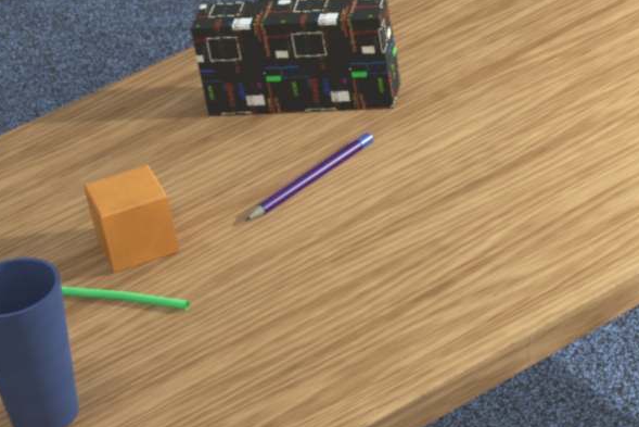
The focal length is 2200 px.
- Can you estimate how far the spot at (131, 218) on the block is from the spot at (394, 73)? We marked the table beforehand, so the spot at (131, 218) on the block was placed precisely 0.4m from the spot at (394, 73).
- 0.4m
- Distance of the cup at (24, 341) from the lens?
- Approx. 2.02m
